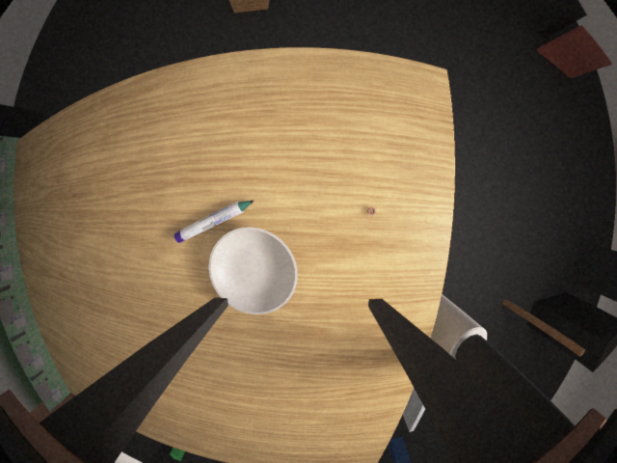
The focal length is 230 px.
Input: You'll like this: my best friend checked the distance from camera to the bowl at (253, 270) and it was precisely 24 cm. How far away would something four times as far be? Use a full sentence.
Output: That comes to 96 cm.
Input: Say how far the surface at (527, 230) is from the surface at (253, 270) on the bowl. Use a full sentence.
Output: The segment joining the surface at (253, 270) on the bowl and the surface at (527, 230) has a length of 151.6 cm.
